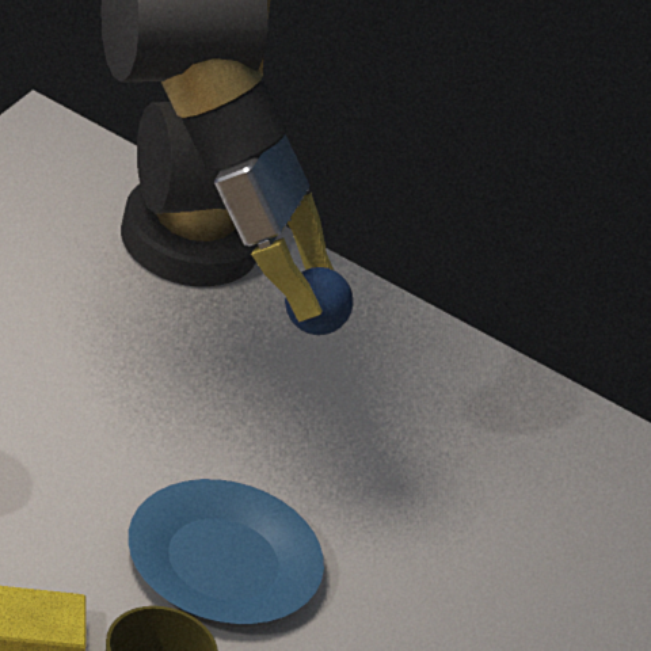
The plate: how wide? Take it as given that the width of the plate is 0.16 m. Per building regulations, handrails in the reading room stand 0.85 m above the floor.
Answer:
0.16 m wide.
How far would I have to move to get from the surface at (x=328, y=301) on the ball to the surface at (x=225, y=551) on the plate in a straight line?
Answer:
It comes to 0.22 m.
